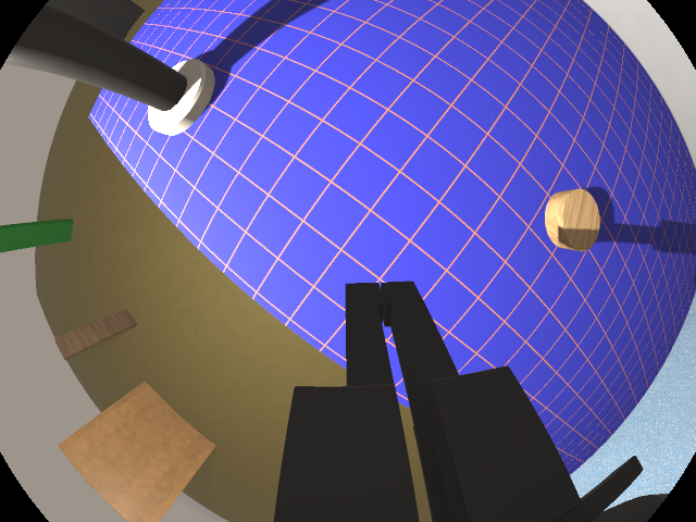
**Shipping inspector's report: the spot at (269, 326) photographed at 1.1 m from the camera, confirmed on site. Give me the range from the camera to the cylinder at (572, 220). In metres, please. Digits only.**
0.137

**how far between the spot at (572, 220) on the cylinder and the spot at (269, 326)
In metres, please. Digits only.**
1.162

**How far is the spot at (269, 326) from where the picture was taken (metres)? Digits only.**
1.1

